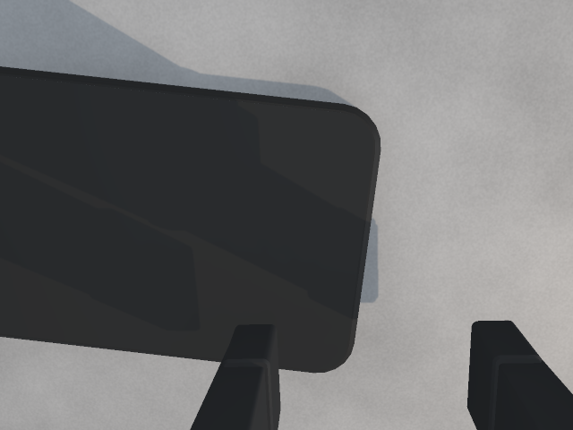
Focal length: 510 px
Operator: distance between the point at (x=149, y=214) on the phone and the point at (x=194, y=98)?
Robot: ~3.3 centimetres.
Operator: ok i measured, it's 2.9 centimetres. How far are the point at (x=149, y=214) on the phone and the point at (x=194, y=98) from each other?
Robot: 2.9 centimetres.
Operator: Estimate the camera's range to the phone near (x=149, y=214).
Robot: ~12.1 centimetres.
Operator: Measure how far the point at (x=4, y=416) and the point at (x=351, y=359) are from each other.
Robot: ~9.8 centimetres.
